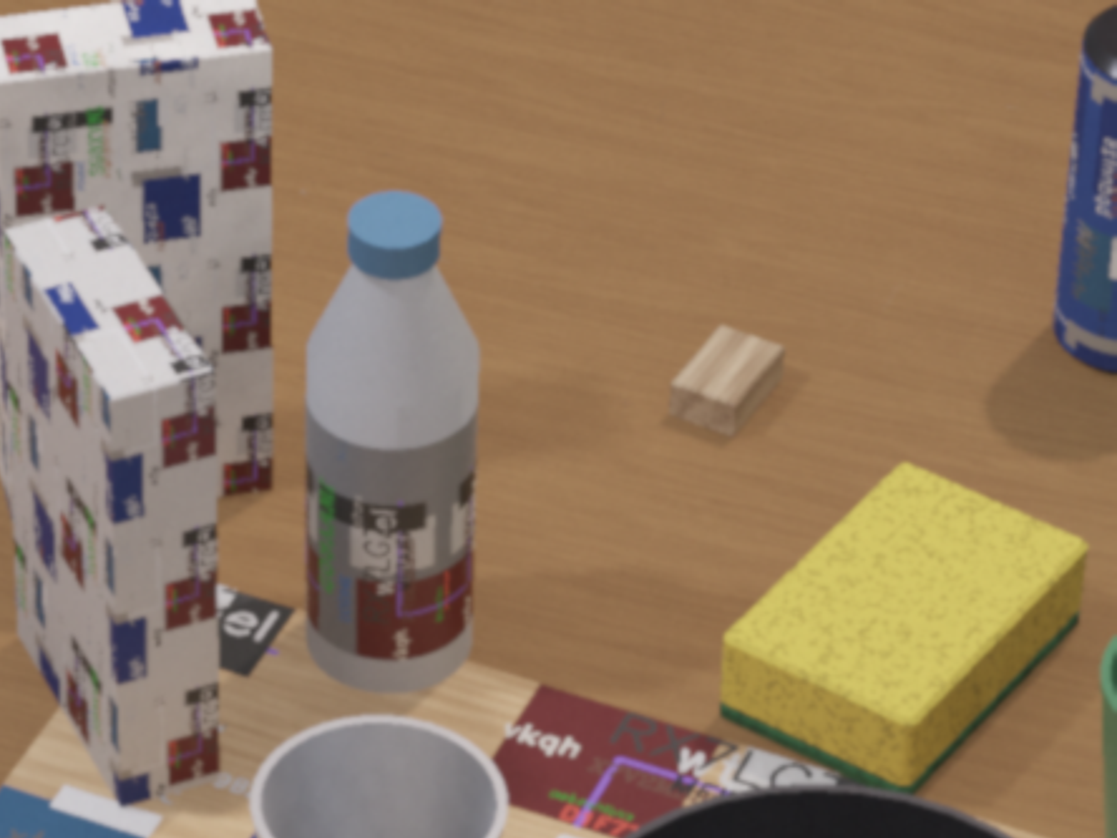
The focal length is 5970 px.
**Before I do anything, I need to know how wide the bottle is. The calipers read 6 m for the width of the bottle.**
6 m can't be right. It looks like about 6 centimetres.

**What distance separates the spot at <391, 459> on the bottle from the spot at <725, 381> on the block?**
approx. 21 centimetres

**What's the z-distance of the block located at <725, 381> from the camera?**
approx. 211 centimetres

